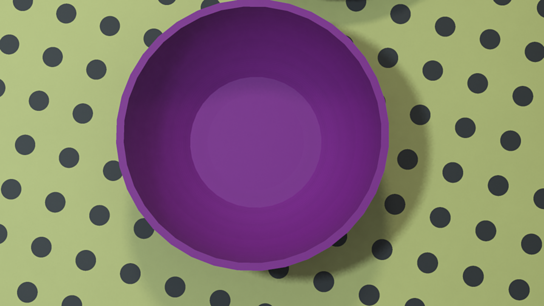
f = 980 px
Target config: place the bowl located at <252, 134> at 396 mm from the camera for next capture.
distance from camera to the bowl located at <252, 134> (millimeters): 417
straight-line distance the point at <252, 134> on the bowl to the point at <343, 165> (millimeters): 41
